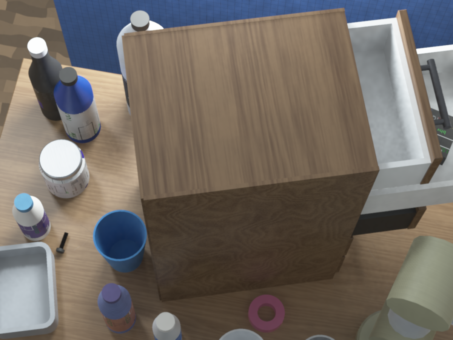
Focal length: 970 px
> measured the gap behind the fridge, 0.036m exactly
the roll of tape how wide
0.06m
